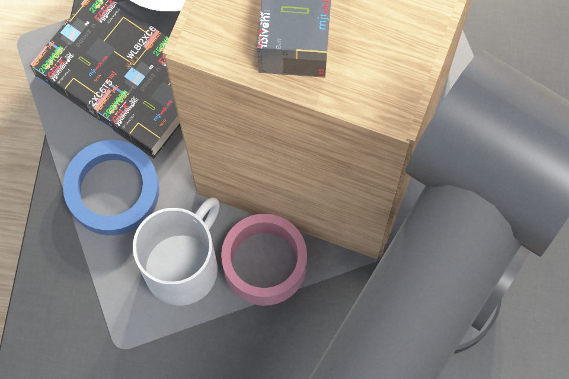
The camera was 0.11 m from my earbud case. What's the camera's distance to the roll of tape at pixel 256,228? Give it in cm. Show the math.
Actual span ≈ 9.5 cm
Edges: (221, 259), (306, 259)
Span in pixels = 306 - 221 = 85 px
Focal length ≈ 1290 px
Distance = focal length · actual span / span in pixels = 1290 · 9.5 / 85 = 144.2 cm
